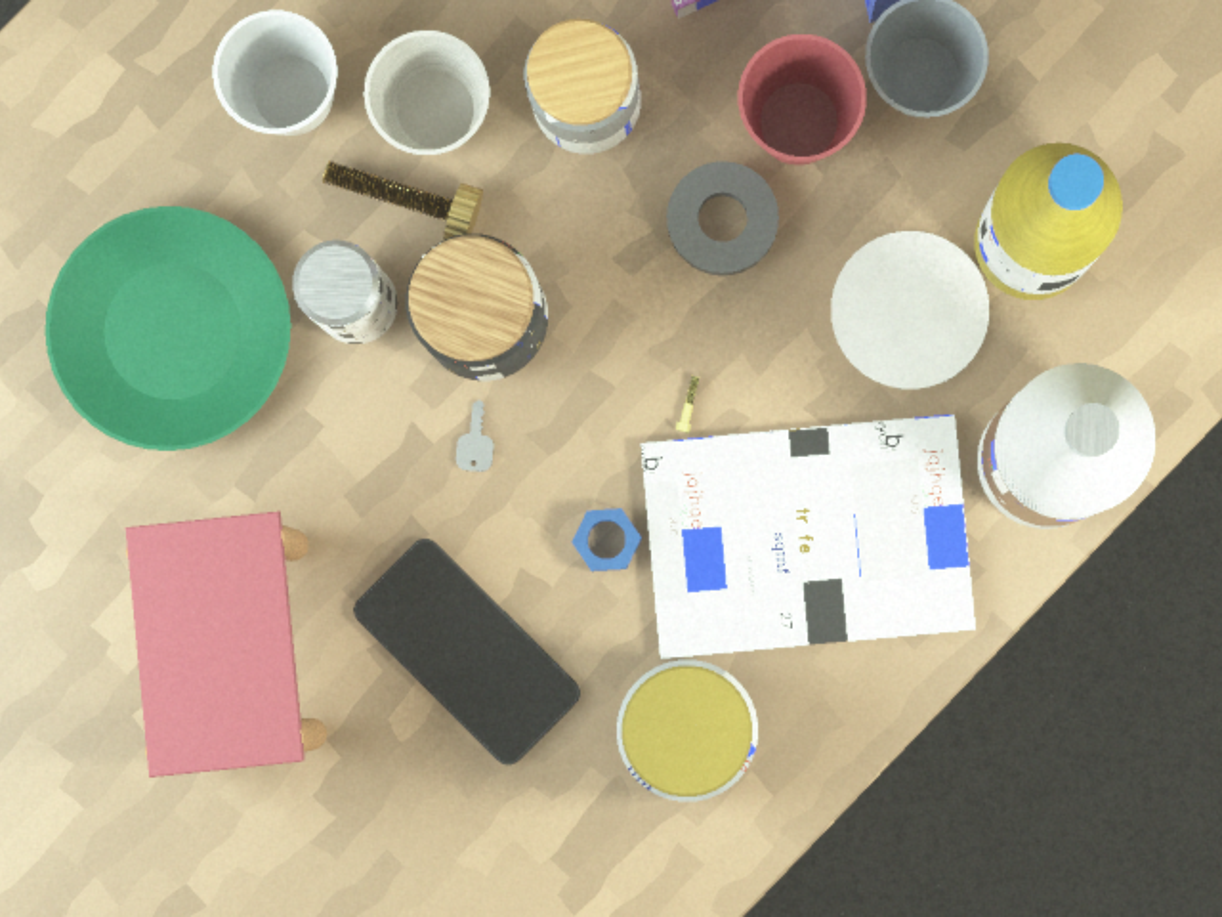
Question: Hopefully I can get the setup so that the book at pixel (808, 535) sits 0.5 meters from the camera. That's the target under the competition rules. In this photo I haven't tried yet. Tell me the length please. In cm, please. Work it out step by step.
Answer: Distance ≈ 236.4 cm
Edges: (652, 550), (962, 522)
Apparent size = sqrt((962 - 652)^2 + (550 - 522)^2) = 311 px
Focal length ≈ 3690 px
Real size = distance * apparent size / focal length = 236.4 * 311 / 3690 = 19.9 cm
